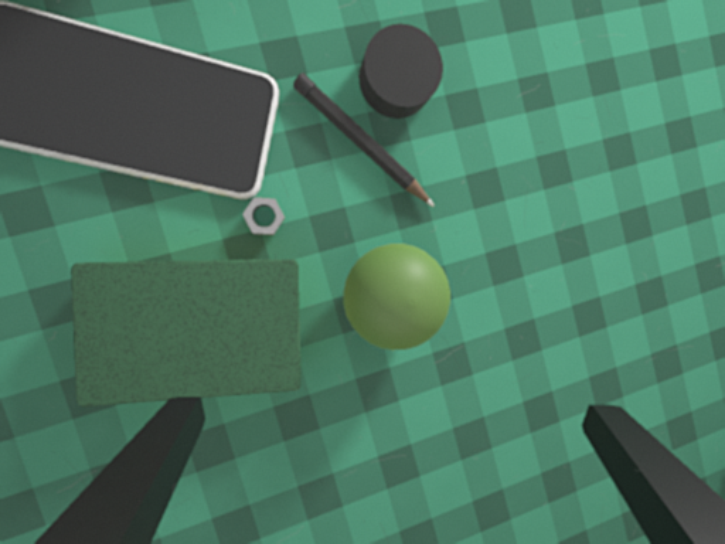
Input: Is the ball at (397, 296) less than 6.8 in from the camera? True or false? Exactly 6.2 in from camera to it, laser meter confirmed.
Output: True.
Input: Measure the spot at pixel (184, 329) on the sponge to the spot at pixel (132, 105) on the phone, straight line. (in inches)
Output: ~4.1 in.
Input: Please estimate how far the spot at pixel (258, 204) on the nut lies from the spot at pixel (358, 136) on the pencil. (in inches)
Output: ~2.3 in.
